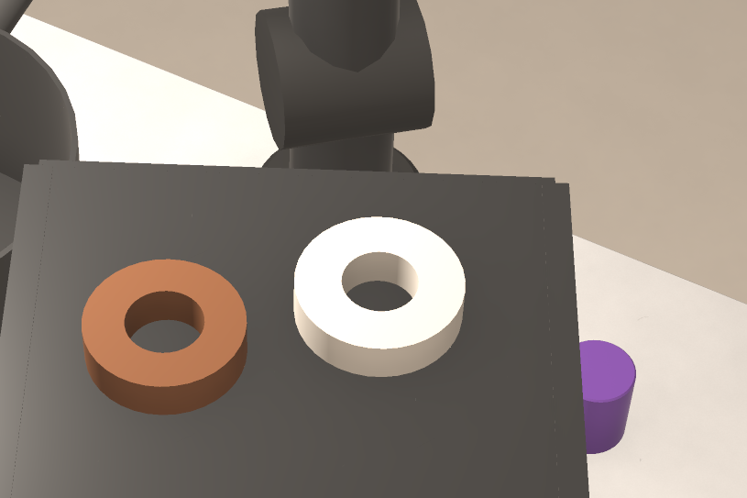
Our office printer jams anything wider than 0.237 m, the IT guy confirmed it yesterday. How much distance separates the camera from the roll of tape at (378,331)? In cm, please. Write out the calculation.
Physical span: about 7.0 cm
Edges: (294, 296), (464, 296)
Span in the image = 464 - 294 = 170 px
Focal length: about 2180 px
Distance = focal length * physical span / span in the image = 2180 * 7.0 / 170 = 89.8 cm
